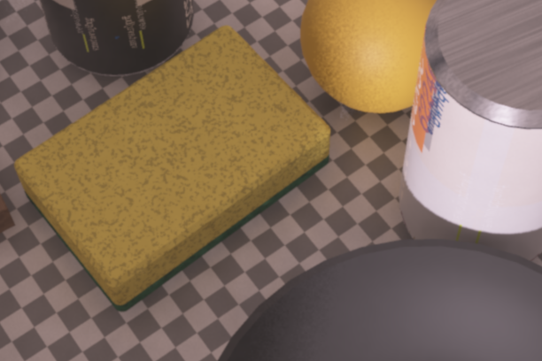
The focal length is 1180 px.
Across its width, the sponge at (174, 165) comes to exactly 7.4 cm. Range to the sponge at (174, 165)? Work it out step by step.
Actual size ~ 7.4 cm, as given
Endpoints: (125, 90), (231, 234)
Apparent size = sqrt((231 - 125)**2 + (234 - 90)**2) = 179 px
Distance = focal length * actual size / apparent size = 1180 * 7.4 / 179 = 48.8 cm
